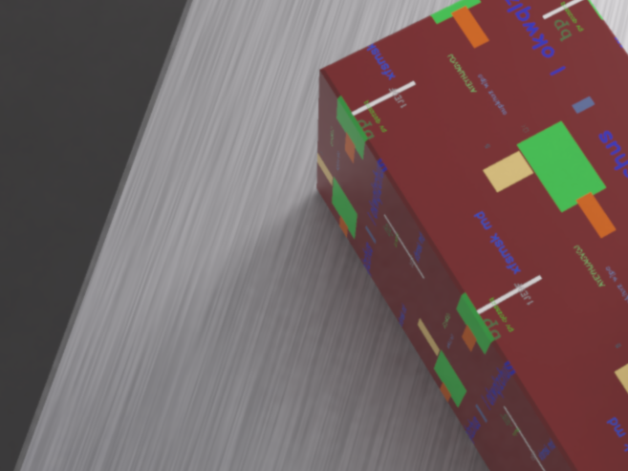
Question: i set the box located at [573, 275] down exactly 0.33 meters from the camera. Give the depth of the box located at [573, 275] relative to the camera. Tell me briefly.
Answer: The box located at [573, 275] has a depth from the camera of 0.33 meters.

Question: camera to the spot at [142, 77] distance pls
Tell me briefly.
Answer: In camera coordinates, the spot at [142, 77] has a depth of 1.518 meters.

